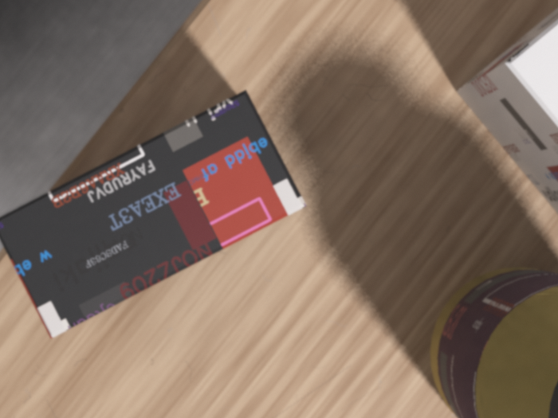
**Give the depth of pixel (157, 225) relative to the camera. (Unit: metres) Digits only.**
0.303

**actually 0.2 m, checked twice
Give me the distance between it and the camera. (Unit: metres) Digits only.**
0.2

